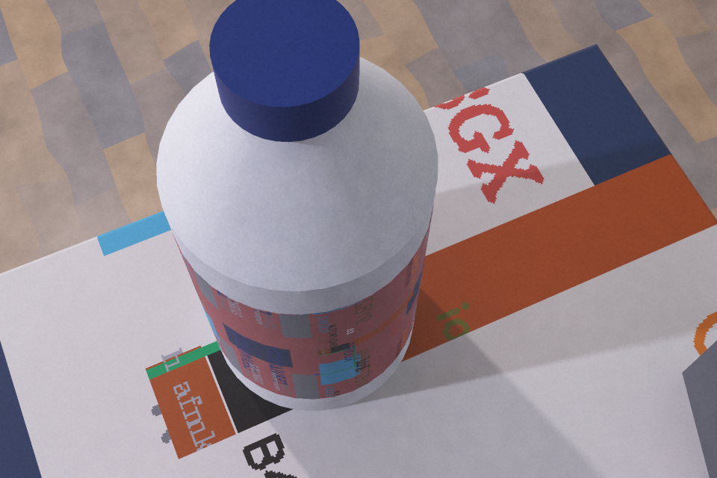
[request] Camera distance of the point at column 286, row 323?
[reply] 23.3 centimetres
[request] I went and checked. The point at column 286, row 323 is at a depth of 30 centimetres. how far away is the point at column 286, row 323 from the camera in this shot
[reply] 30 centimetres
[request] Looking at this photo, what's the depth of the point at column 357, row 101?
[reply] 26 centimetres
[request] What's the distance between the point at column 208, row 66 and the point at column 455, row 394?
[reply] 123.7 centimetres
